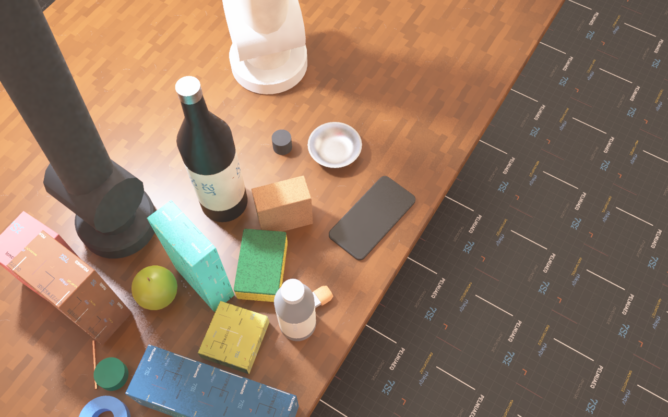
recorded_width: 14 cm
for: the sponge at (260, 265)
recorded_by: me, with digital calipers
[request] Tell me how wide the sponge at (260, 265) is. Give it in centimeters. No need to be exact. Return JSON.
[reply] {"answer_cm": 14}
